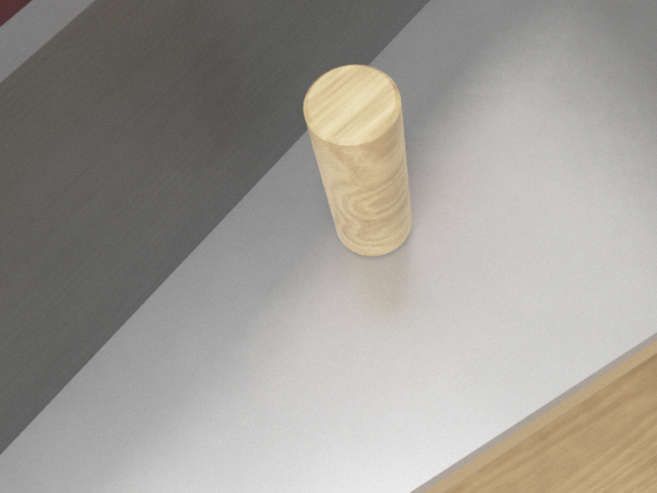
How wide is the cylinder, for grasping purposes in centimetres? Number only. 2.6
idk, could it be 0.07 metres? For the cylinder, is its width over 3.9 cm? No
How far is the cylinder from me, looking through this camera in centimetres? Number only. 22.7
